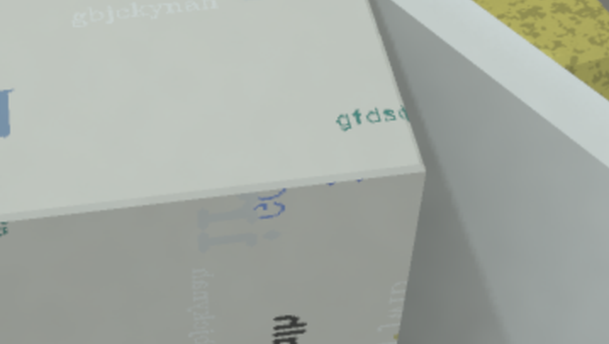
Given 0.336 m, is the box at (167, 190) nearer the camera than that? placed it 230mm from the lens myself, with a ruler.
Yes.

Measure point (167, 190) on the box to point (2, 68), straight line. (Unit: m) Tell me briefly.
A straight line from point (167, 190) on the box to point (2, 68) would be 0.044 m long.

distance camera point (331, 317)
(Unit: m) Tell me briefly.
In camera coordinates, point (331, 317) has a depth of 0.267 m.

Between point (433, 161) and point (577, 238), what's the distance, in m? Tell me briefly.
Measured point to point, point (433, 161) and point (577, 238) are 0.045 m apart.

